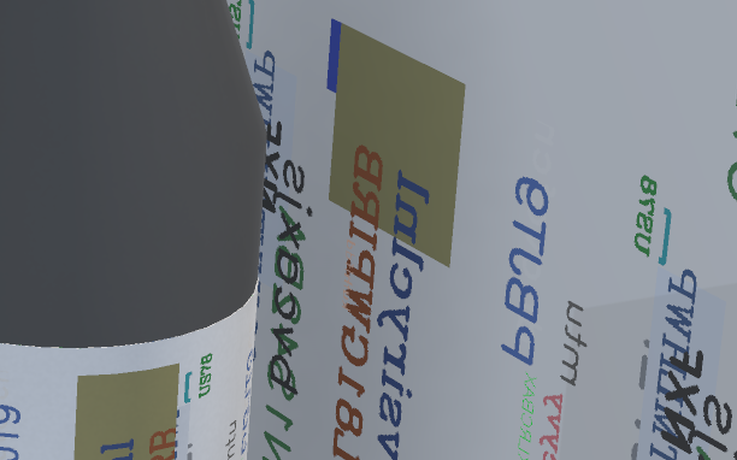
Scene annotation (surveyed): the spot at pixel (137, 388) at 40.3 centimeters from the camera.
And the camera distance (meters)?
0.403m.

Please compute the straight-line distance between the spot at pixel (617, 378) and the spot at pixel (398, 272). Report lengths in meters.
About 0.042m.

